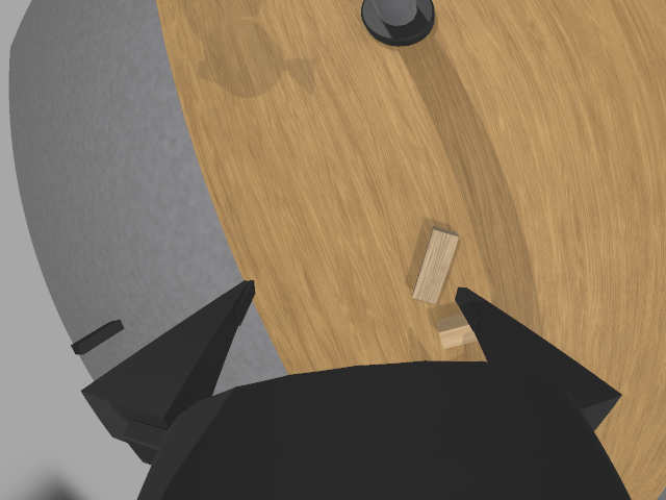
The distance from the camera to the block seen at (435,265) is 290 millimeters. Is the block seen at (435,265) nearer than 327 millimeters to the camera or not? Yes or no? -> yes
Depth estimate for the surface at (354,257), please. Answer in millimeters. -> about 334 millimeters
